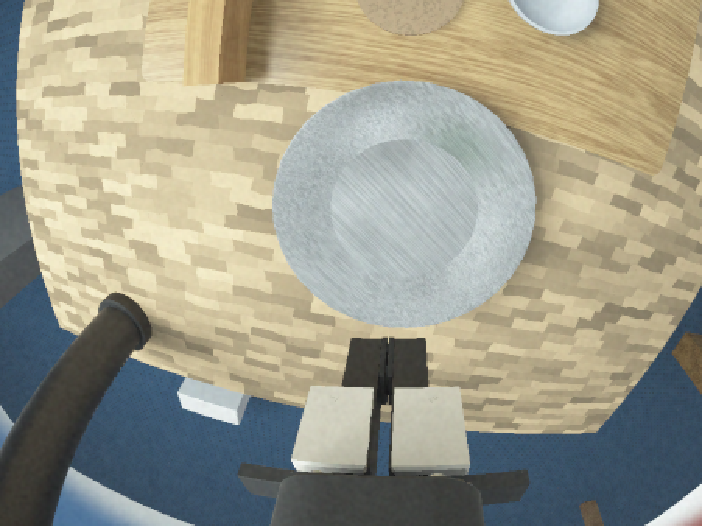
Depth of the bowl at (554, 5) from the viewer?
8.1 inches.
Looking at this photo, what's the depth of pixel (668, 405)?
53.7 inches.
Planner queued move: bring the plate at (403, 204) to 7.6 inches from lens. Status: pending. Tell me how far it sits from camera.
12.4 inches.
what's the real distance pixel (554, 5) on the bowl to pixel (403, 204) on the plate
9.1 inches.
